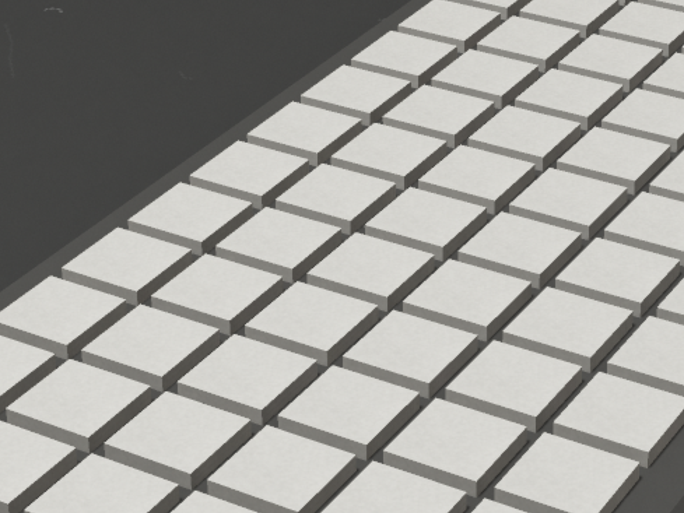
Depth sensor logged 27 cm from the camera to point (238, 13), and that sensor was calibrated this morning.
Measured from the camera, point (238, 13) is 27 cm away.
